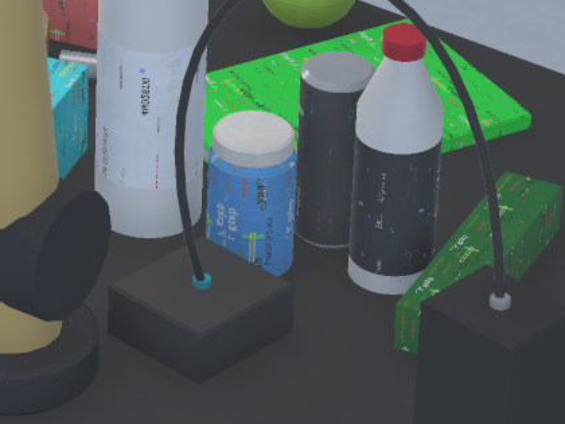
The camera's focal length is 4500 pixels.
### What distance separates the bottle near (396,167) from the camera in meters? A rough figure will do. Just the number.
3.1

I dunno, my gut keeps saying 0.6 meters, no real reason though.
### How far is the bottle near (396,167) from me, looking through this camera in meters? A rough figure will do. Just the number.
3.1

